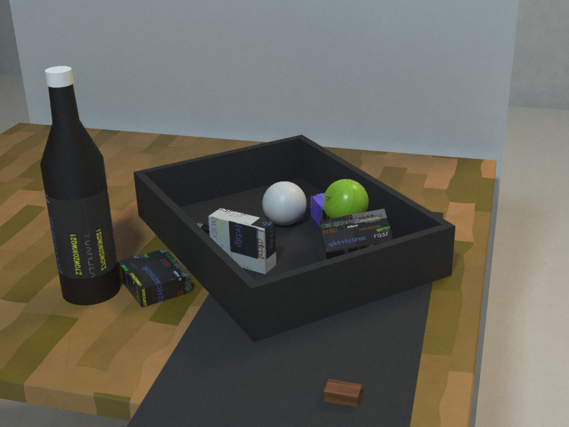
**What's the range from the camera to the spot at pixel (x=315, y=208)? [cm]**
122.5 centimetres

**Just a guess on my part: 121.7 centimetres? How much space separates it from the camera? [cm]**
122.5 centimetres

